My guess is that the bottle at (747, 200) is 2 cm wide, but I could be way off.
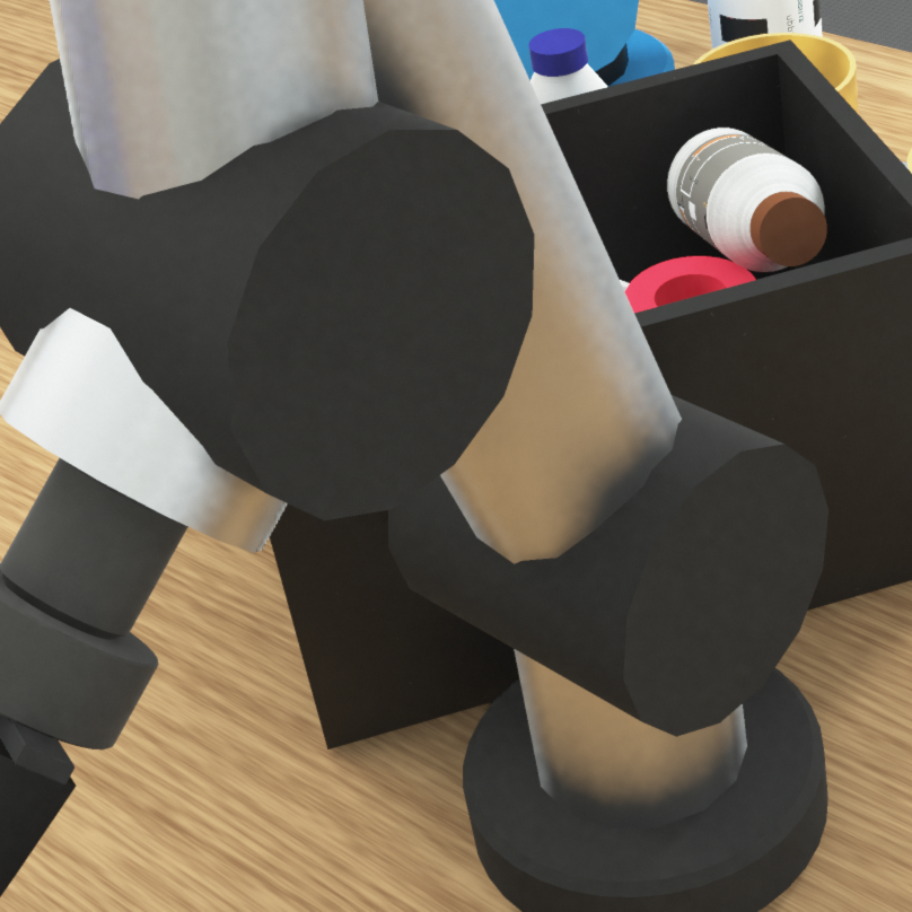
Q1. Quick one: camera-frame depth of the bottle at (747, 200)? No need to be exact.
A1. It's 92 cm away.

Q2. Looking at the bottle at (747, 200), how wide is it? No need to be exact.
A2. It's about 5 cm across.

